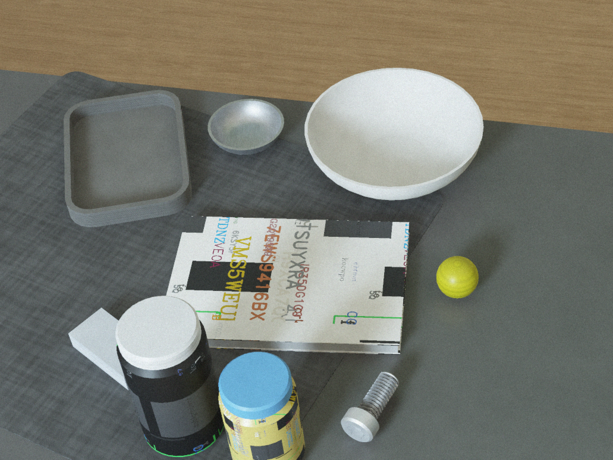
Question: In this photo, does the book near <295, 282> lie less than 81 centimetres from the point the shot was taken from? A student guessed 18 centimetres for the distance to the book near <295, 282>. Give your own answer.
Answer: No

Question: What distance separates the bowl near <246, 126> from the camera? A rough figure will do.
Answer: 128 centimetres

